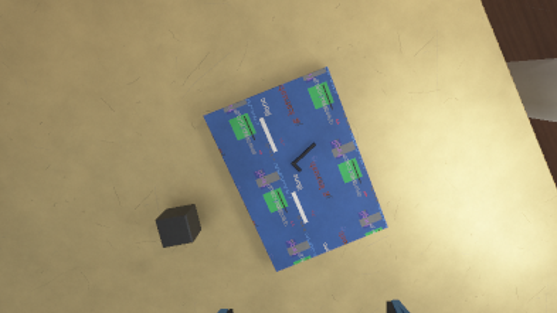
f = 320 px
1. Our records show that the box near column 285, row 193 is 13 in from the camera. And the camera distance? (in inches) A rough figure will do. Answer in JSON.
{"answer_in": 13}
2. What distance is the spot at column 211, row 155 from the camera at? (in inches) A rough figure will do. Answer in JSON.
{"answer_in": 14}
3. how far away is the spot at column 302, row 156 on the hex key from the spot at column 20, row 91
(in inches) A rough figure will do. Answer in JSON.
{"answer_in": 11}
